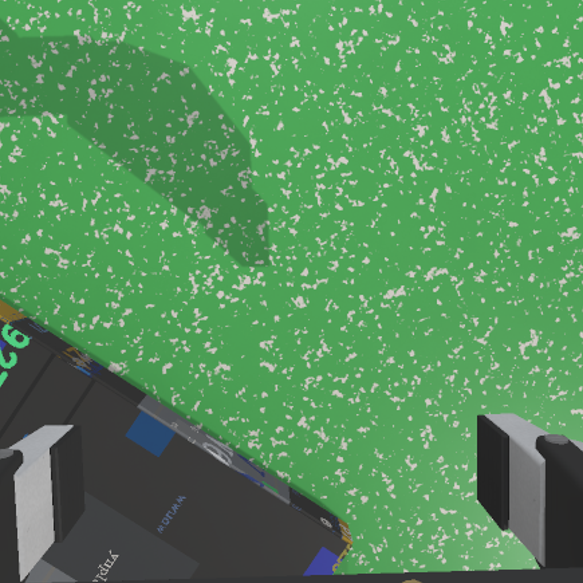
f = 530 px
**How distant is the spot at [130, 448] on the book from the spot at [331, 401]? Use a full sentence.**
Between the spot at [130, 448] on the book and the spot at [331, 401], the distance is 0.079 m.

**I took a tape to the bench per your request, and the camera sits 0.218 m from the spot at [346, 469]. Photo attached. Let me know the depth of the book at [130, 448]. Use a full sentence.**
The camera is separated from the book at [130, 448] by 0.198 m.

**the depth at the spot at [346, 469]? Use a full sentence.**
The range from the camera to the spot at [346, 469] is 0.218 m.

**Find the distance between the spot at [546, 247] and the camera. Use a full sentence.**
Along the camera's viewing axis, the spot at [546, 247] is 0.215 m out.

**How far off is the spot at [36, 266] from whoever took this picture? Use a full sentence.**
The distance from the camera to the spot at [36, 266] is 0.206 m.

